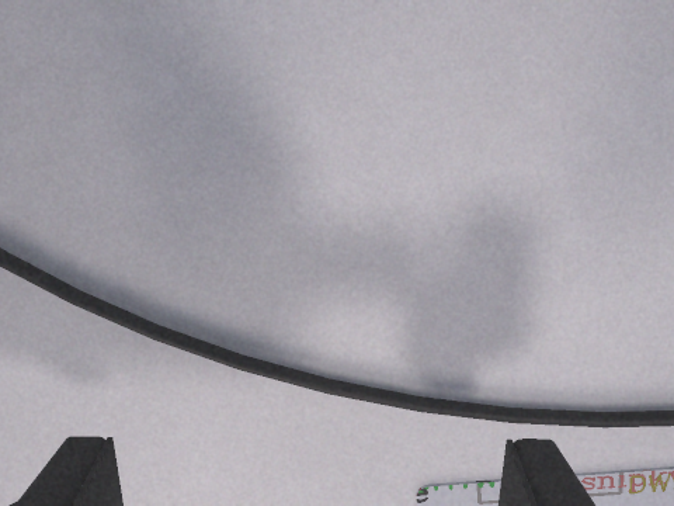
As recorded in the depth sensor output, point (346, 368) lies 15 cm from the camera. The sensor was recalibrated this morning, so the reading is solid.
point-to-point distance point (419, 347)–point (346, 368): 2 cm
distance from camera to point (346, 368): 15 cm
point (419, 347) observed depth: 15 cm
